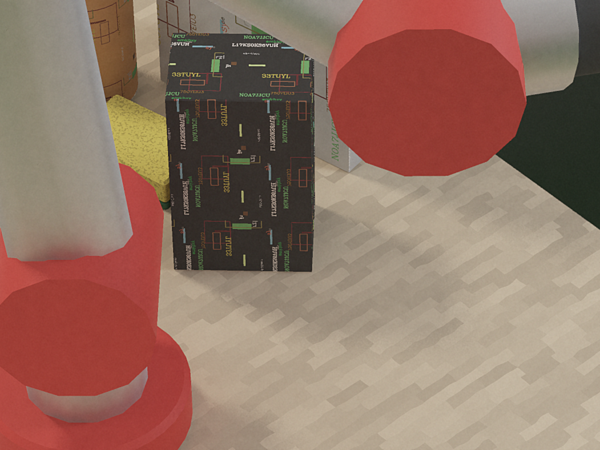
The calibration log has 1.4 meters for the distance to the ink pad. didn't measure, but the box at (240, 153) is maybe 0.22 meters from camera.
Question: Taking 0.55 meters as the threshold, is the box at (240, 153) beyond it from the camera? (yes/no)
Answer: Yes

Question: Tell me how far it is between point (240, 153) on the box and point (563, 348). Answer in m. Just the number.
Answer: 0.24

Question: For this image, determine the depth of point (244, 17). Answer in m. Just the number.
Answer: 1.46

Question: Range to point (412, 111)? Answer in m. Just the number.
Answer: 1.43

